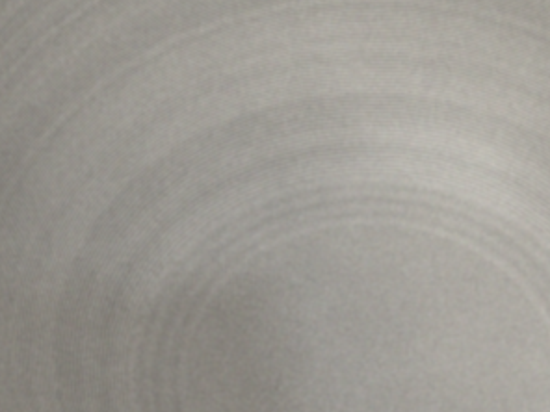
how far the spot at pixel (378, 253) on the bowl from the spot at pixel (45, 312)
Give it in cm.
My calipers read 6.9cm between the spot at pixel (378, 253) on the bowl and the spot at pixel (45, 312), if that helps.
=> That's given as 6.9cm.
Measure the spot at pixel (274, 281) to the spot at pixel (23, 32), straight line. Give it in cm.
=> Straight line: 6.9cm.
